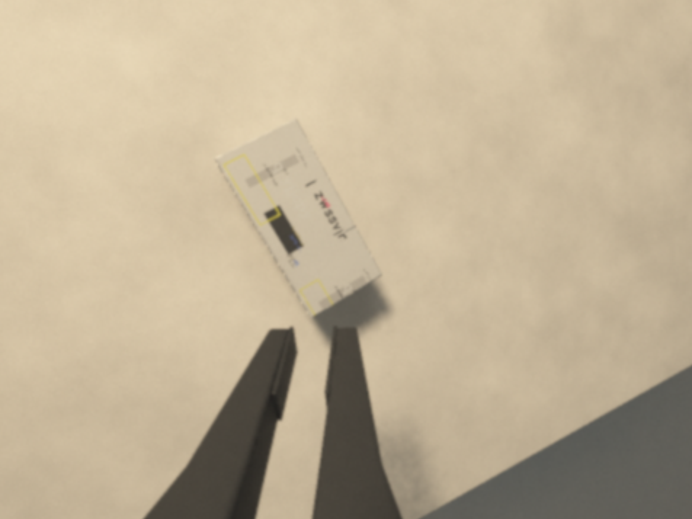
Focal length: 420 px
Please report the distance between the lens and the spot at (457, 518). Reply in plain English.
The depth is 99.1 cm.

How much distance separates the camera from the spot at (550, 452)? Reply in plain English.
The depth is 103.6 cm.

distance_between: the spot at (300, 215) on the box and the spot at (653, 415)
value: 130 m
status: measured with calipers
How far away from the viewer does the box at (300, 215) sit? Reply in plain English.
About 21.4 cm.

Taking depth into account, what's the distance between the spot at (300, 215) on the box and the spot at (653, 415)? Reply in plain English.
Roughly 133.9 cm. The 130 m figure must have the wrong number or unit.

